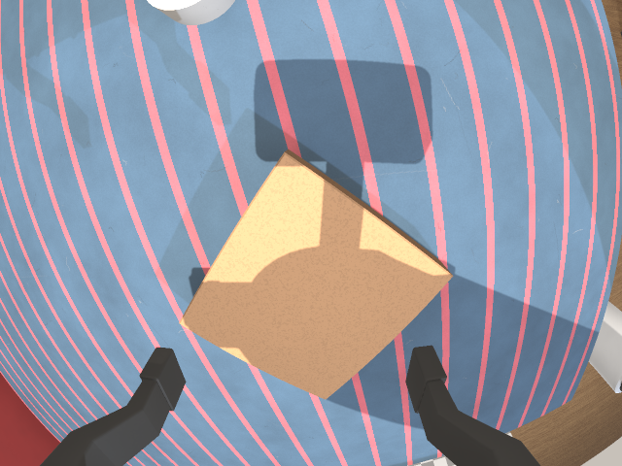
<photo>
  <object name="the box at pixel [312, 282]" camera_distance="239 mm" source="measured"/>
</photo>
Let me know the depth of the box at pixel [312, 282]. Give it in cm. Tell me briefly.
23.9 cm.

